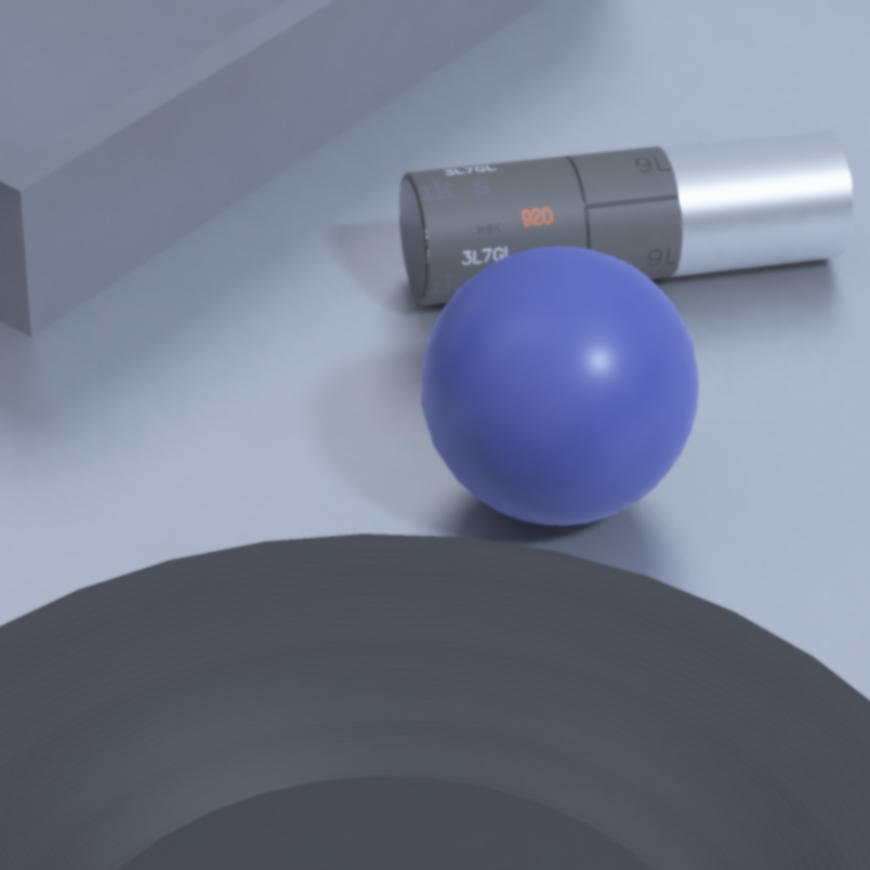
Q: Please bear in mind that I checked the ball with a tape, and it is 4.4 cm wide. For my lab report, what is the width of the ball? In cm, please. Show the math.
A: Physical size: about 4.4 cm (from the question)
Answer: 4.4 cm
